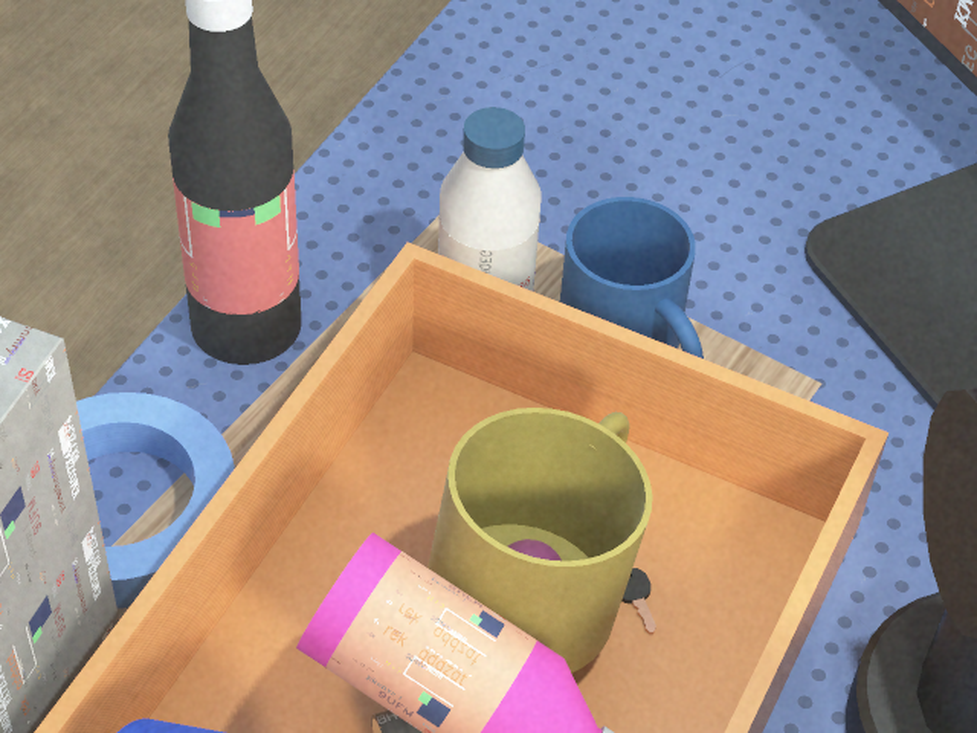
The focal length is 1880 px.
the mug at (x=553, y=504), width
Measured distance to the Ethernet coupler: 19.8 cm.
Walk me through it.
Depth ~ 81.5 cm
Edge pixels: (442, 491), (635, 555)
Size in pixels = sqrt((635 - 442)**2 + (555 - 491)**2) = 203 px
Real size = depth * size in pixels / focal length = 81.5 * 203 / 1880 = 8.8 cm
